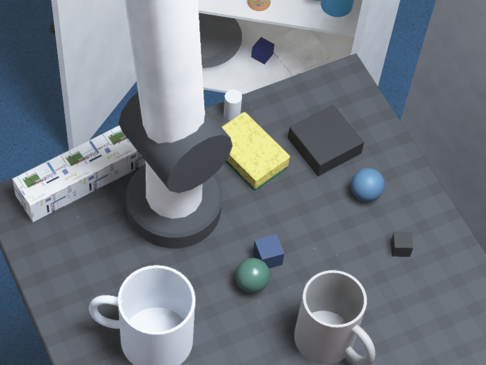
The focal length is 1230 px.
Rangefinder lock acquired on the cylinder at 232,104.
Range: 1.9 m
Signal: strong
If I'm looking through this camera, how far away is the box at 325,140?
It's 1.88 m away.
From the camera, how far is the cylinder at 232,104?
That's given as 1.9 m.
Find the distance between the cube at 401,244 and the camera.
That's 1.8 m.
